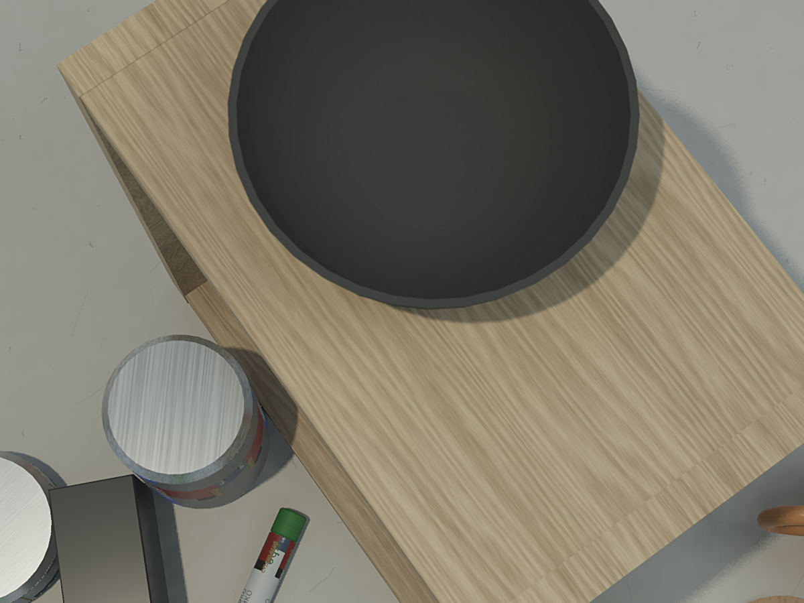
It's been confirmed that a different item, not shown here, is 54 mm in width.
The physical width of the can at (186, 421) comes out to 72 mm.
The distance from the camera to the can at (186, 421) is 765 mm.
